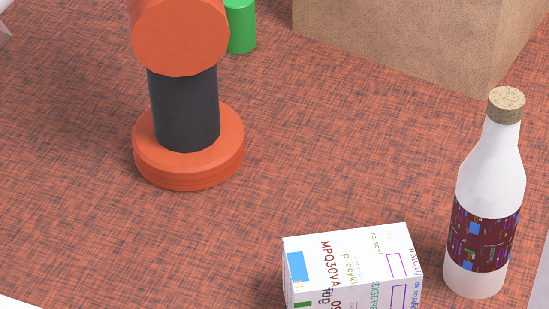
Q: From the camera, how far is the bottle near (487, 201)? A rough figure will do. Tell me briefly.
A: Roughly 90 cm.
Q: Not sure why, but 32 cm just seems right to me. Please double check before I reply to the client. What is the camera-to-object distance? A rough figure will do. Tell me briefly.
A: Roughly 90 cm from the viewpoint.
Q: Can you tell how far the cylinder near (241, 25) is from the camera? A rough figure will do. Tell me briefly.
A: 124 cm from the camera.
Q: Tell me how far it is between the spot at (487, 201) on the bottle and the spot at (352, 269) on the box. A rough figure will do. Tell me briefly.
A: Straight line: 13 cm.
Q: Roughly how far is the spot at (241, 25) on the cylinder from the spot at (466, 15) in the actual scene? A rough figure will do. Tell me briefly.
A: roughly 27 cm
